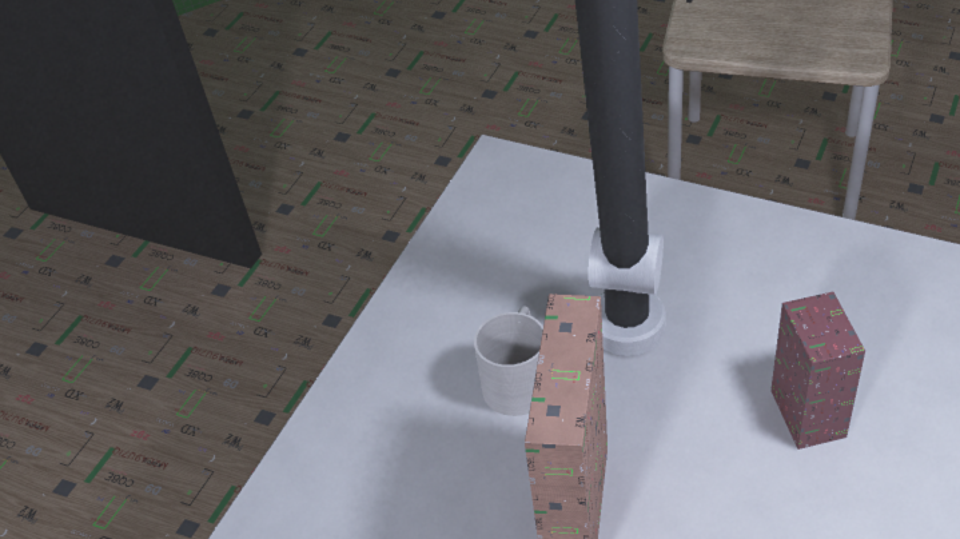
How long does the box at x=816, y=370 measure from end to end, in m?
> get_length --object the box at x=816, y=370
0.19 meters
0.19 meters
